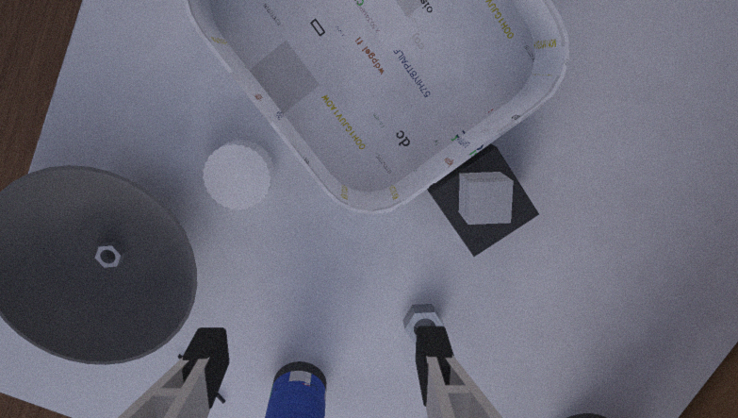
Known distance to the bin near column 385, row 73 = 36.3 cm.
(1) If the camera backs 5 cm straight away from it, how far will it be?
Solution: 41.3 cm
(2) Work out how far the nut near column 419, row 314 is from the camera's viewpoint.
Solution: 40.7 cm
